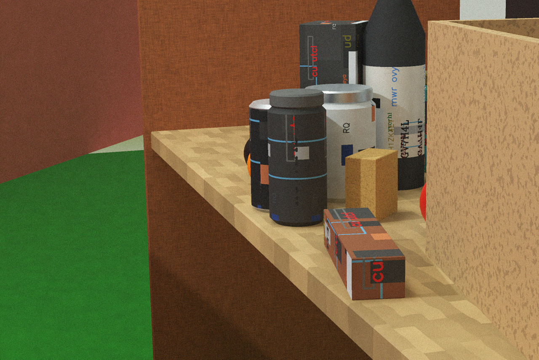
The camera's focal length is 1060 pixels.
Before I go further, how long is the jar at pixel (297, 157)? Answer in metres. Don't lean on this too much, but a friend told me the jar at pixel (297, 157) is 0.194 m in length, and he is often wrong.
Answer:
around 0.145 m
